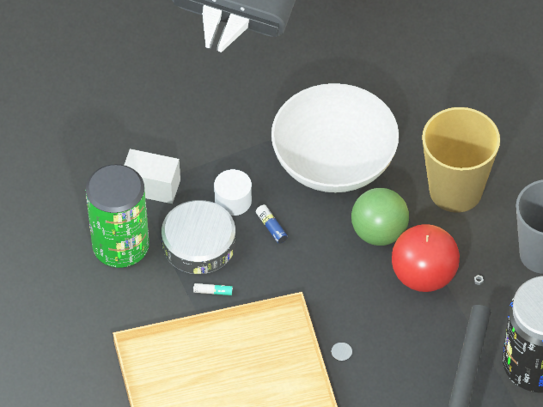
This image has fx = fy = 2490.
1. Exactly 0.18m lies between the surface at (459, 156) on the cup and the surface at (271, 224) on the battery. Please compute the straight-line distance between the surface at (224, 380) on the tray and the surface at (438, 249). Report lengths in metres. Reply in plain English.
0.21m
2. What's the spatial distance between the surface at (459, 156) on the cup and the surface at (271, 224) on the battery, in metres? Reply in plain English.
0.18m
